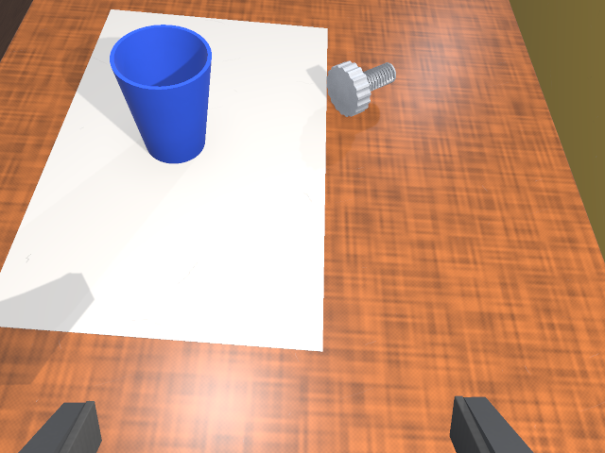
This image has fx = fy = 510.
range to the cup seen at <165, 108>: 0.369 m.
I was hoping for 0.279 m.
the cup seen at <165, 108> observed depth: 0.369 m.
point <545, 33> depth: 0.828 m.
